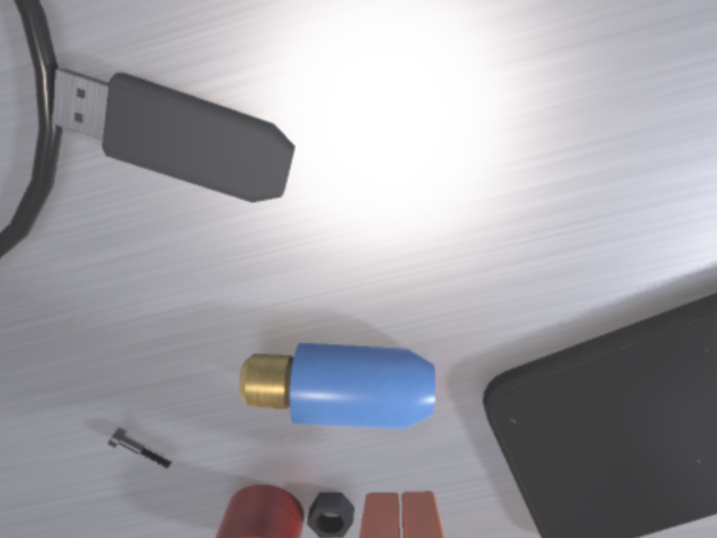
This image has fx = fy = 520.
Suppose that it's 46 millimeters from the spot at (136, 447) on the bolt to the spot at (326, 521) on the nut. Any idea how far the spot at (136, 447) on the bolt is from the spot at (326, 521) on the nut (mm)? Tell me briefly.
The stated value is 46 millimeters.
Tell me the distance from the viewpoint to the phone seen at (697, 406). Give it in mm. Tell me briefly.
99 millimeters.
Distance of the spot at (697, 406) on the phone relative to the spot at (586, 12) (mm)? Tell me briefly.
76 millimeters
